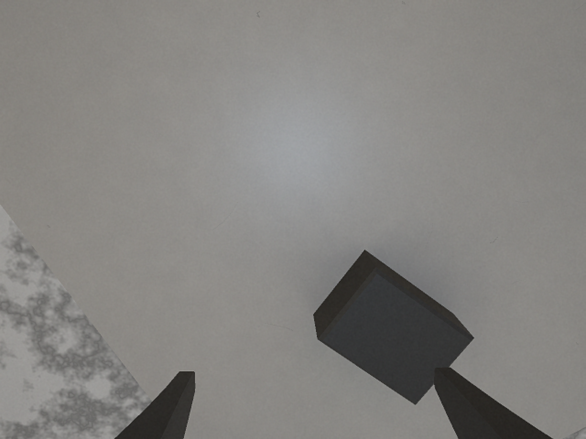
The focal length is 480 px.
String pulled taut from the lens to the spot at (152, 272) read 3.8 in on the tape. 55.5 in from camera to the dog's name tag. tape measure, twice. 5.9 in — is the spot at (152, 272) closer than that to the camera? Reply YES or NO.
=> YES
